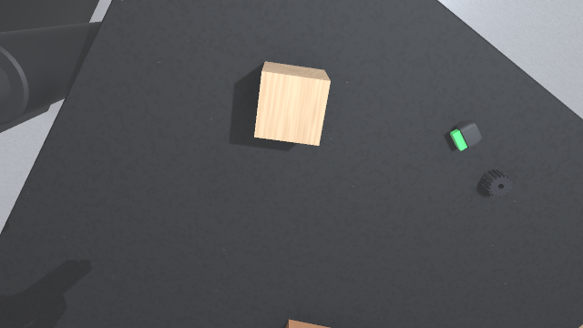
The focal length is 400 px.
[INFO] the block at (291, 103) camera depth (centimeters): 36.7
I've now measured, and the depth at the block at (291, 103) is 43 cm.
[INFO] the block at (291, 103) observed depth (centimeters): 43
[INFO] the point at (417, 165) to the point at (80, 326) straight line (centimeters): 57.9
